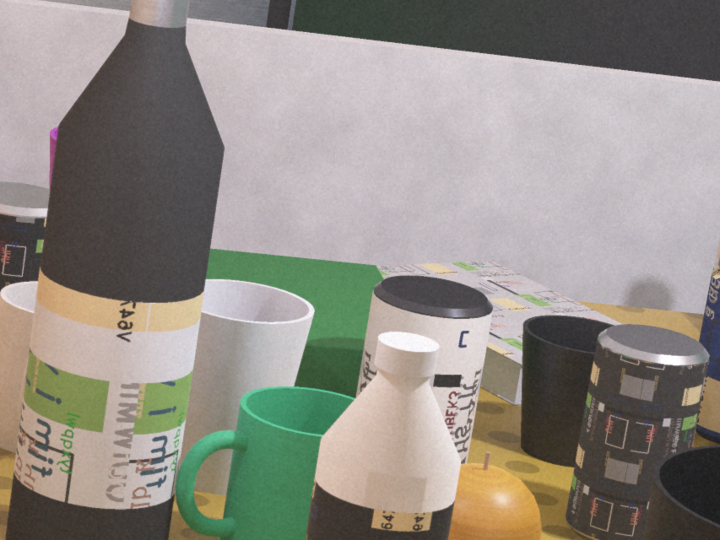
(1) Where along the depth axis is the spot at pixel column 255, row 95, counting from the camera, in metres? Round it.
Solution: 2.4 meters
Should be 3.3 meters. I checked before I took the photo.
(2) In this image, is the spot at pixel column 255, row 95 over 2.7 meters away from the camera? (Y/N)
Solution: Y
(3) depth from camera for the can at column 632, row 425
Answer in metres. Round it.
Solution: 2.4 meters
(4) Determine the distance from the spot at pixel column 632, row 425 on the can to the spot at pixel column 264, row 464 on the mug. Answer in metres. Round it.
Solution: 0.3 meters
